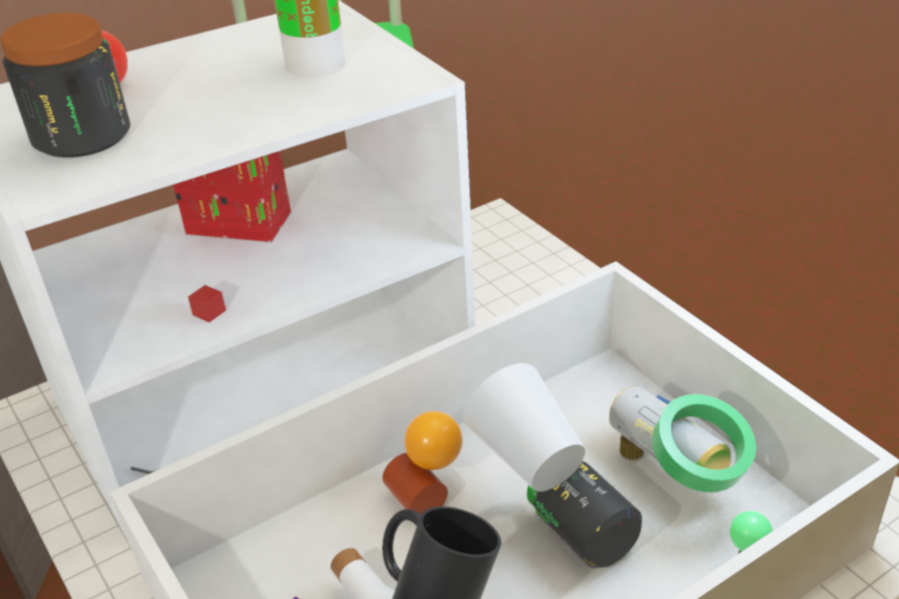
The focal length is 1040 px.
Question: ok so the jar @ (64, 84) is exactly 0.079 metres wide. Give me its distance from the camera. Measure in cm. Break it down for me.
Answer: Real size = 7.9 cm (as stated)
Edges: (15, 98), (116, 71)
Size in pixels = √((116 − 15)² + (98 − 71)²) = 105 px
Distance = focal length × real size / size in pixels = 1040 × 7.9 / 105 = 78.2 cm
